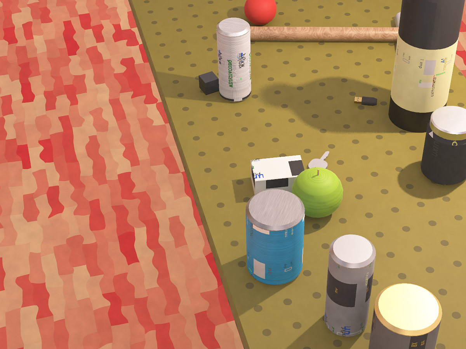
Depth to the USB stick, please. around 1.39 m
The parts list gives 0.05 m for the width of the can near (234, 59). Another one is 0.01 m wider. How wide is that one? 0.06 m
